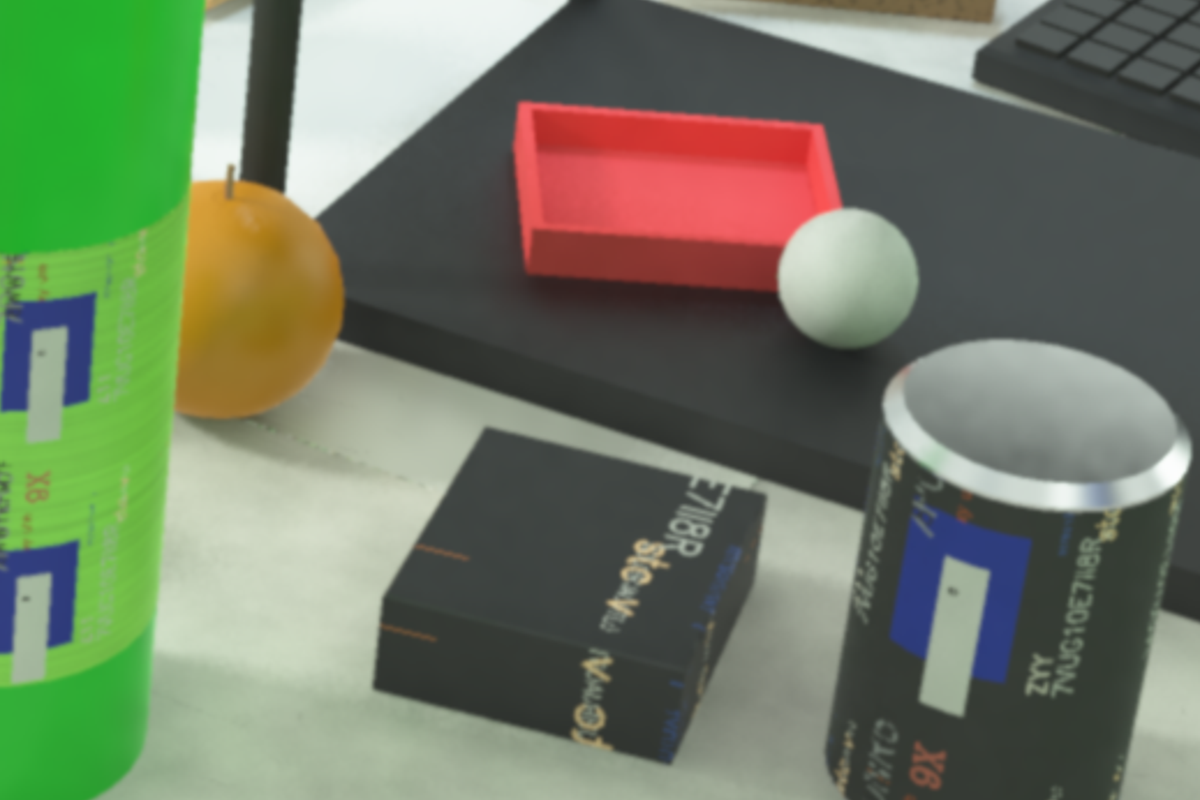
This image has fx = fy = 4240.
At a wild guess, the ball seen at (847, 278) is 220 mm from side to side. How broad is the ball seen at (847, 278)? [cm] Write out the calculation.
Depth ~ 120.2 cm
Endpoints: (798, 230), (896, 328)
Size in the image = sqrt((896 - 798)**2 + (328 - 230)**2) = 139 px
Physical size = depth * size in the image / focal length = 120.2 * 139 / 4240 = 3.9 cm
